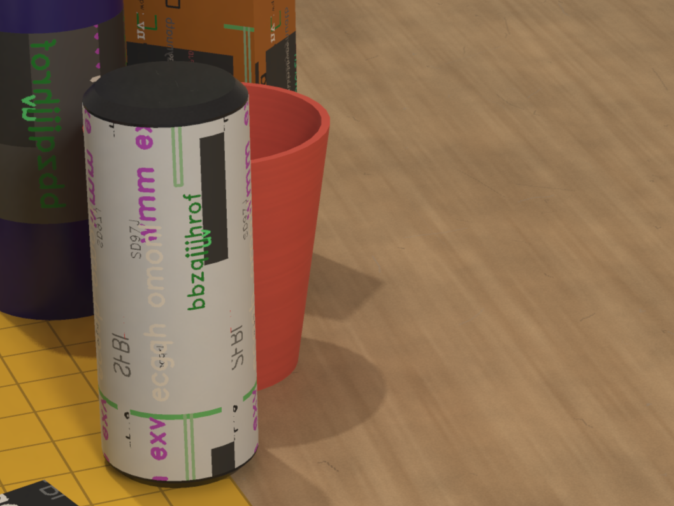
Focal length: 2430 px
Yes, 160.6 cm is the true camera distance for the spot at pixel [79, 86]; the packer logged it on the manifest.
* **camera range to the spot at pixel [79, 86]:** 160.6 cm.
